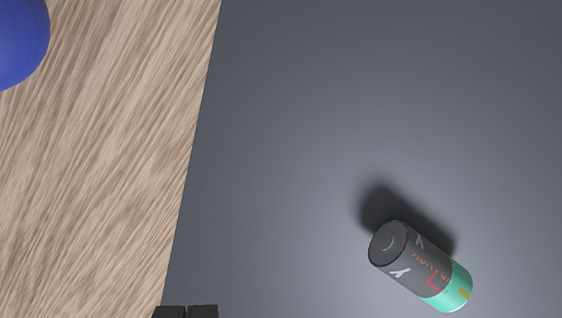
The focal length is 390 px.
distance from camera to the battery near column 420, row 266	233 mm
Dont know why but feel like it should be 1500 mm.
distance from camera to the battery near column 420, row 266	233 mm
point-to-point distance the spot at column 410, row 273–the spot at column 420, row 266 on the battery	7 mm
